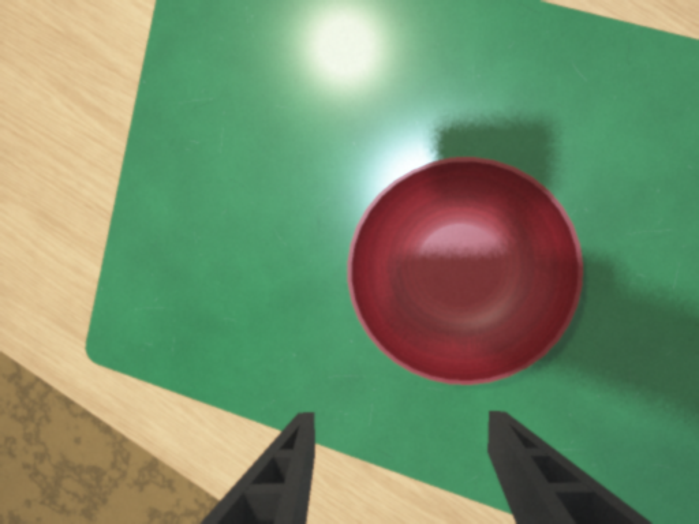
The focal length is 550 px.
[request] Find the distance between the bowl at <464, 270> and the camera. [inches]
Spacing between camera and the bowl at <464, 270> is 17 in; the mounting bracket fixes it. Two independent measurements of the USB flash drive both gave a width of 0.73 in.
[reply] 17 in
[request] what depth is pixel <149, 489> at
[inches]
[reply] 63.2 in
